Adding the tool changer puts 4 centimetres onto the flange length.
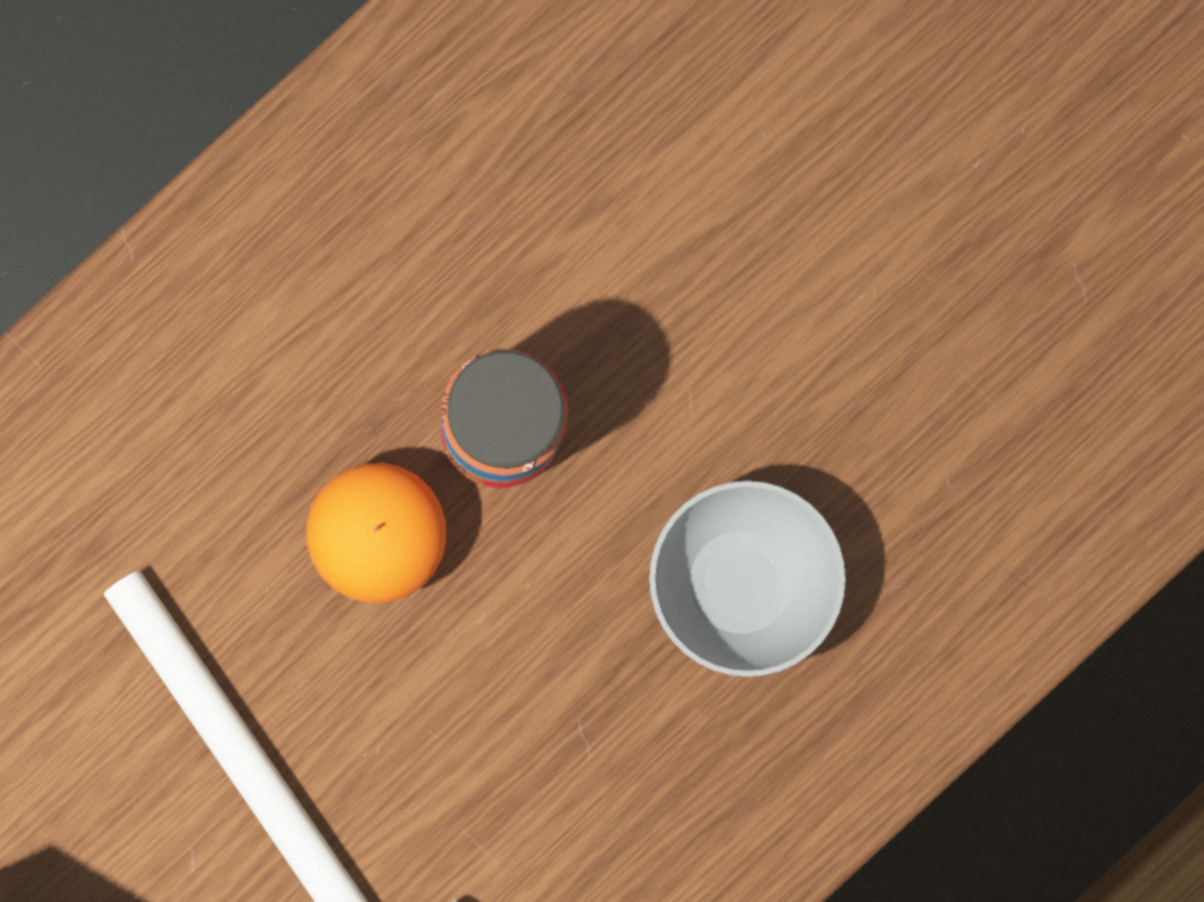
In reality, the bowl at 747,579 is 11 centimetres wide.
